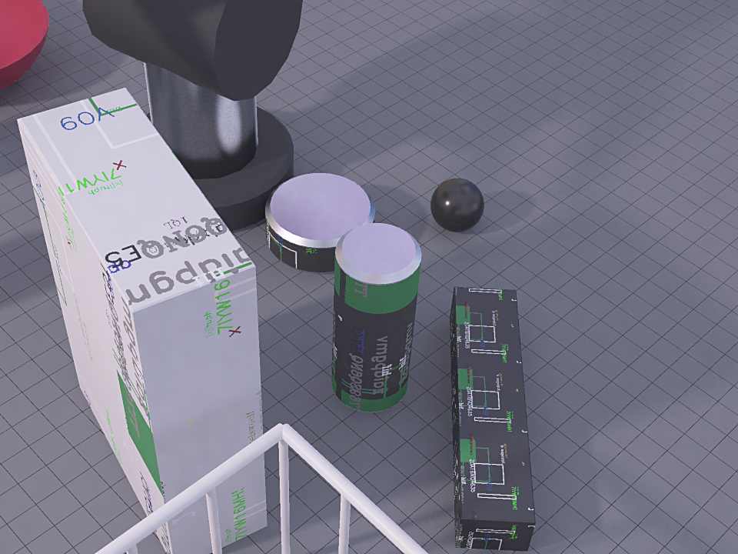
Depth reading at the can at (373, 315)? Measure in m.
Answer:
0.668 m.
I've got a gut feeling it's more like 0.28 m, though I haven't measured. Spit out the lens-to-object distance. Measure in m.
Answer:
0.668 m.
